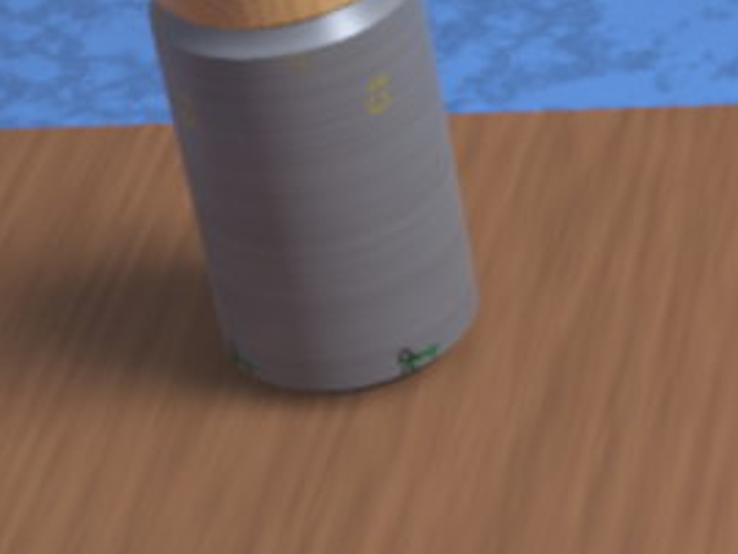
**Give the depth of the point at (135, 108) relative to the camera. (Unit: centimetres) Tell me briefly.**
Around 226 cm.

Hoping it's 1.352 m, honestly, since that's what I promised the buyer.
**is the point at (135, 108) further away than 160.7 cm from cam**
Yes

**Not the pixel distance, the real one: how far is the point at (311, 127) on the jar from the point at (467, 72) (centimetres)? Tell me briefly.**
147.2 cm

